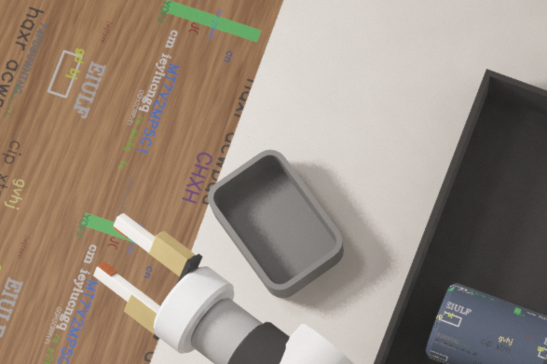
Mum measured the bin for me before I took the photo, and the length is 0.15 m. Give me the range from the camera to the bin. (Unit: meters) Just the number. 2.06
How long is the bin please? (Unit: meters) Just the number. 0.15
